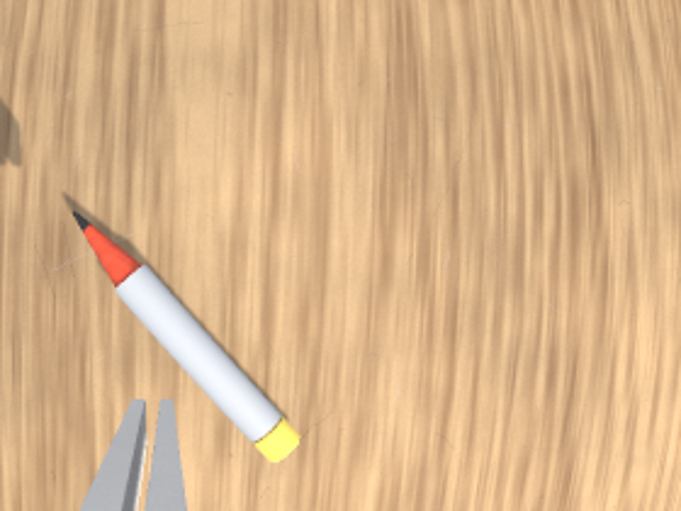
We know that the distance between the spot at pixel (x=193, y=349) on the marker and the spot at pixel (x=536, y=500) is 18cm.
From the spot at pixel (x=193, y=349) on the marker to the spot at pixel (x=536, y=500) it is 18cm.
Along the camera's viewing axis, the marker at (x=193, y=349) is 23.4cm out.
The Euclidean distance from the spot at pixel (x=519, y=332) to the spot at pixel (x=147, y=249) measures 16.6cm.
